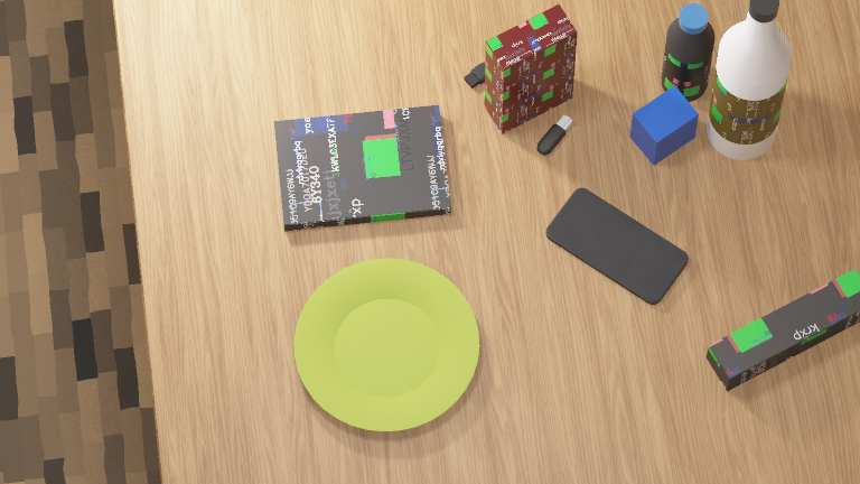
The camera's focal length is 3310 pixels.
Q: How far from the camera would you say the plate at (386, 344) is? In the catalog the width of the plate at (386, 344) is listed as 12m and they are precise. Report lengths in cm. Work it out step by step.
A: 12m can't be right, so I'll go by the picture.
True size ≈ 19.1 cm
Endpoints: (295, 344), (478, 344)
Size in the image = 478 − 295 = 183 px
Depth = focal length × true size ÷ size in the image = 3310 × 19.1 ÷ 183 = 345.5 cm
